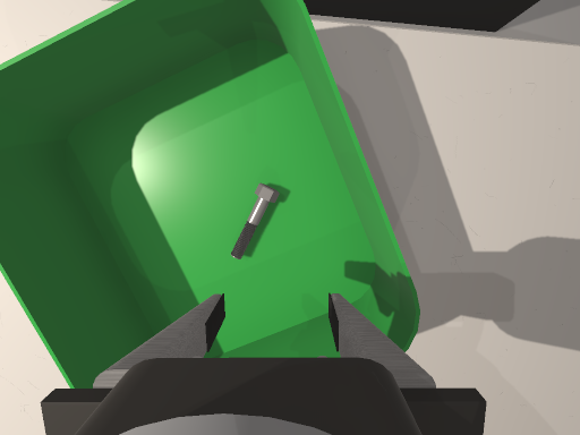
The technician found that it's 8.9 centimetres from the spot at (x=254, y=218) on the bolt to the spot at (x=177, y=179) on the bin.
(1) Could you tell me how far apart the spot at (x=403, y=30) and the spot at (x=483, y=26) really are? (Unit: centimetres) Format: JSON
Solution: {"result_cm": 108.2}
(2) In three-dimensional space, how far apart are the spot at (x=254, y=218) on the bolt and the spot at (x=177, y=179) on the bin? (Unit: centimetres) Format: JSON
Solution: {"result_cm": 8.9}
